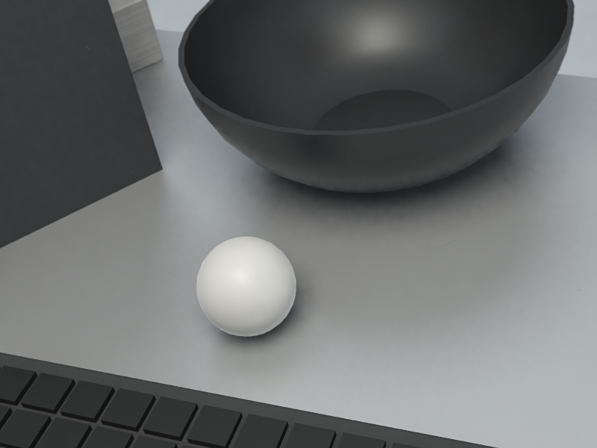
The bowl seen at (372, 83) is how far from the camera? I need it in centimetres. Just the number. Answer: 52.8
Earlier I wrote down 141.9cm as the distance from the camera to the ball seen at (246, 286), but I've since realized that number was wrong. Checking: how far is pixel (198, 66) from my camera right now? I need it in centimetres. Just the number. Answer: 47.4
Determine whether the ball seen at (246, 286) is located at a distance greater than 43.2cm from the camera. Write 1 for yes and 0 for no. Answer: 0
